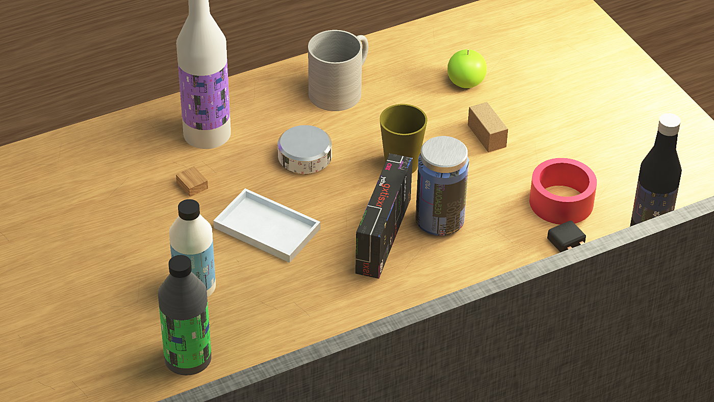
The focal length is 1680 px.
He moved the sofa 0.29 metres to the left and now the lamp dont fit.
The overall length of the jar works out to 0.15 metres.
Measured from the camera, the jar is 2.46 metres away.
